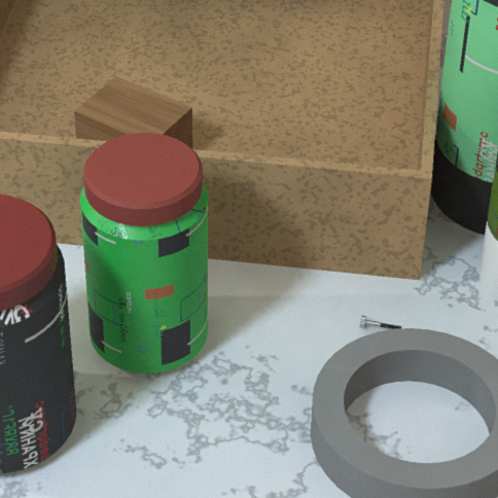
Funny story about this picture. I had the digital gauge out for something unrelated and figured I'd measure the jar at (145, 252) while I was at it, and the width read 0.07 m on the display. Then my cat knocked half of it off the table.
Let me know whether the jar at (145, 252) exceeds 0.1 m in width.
No.
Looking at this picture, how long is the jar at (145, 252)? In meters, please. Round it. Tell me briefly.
0.14 m end to end.
